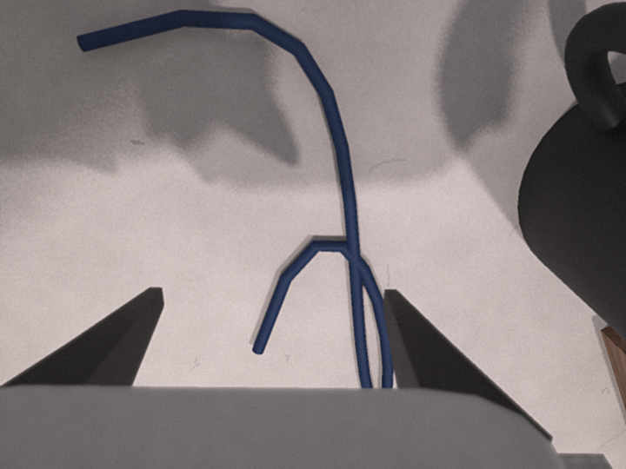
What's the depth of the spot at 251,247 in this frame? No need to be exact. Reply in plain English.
About 17 centimetres from the camera.
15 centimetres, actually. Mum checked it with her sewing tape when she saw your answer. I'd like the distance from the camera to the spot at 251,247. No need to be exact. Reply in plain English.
It's 15 centimetres away.
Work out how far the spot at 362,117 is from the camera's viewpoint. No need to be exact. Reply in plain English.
The camera is 14 centimetres from the spot at 362,117.
